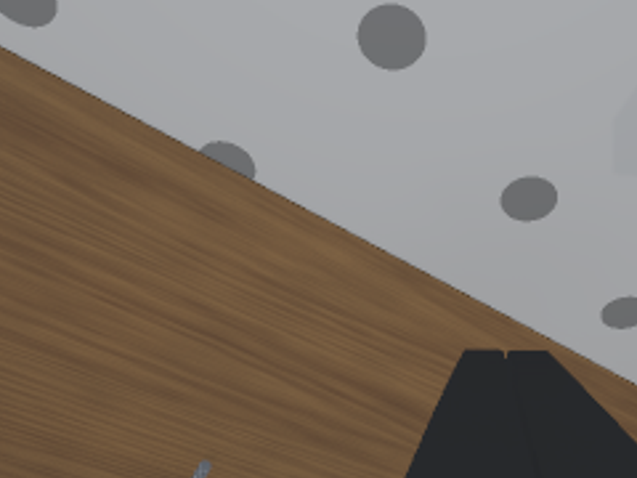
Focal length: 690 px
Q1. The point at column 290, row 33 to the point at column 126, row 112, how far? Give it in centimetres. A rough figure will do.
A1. 4 centimeters

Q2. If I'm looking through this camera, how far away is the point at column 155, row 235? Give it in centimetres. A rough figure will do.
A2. 16 centimeters

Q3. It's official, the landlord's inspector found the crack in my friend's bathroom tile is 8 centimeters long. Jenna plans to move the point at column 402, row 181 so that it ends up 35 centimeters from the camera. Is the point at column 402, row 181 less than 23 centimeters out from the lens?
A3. Yes

